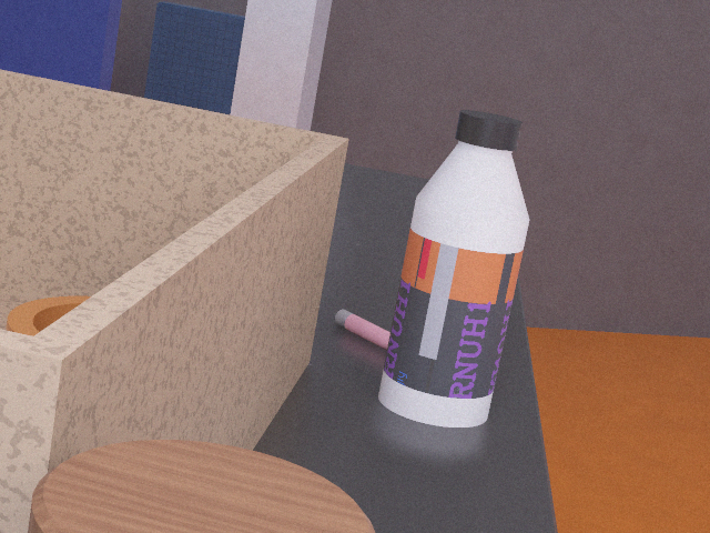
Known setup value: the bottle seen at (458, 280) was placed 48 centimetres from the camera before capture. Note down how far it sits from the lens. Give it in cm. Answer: 48
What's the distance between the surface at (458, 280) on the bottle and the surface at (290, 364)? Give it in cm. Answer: 6.9
